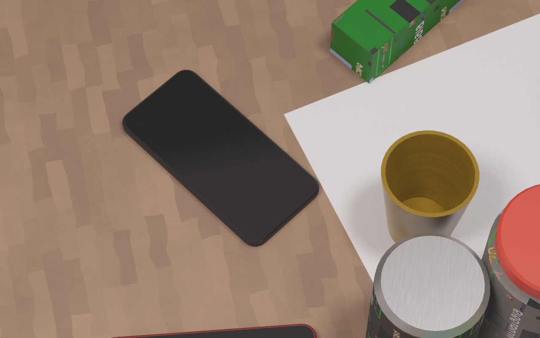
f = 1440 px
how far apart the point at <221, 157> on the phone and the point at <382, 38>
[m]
0.151

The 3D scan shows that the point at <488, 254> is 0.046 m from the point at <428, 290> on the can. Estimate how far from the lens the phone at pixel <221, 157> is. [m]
1.083

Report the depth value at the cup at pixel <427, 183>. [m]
1.056

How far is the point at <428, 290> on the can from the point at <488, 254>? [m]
0.046

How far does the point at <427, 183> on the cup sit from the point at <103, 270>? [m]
0.245

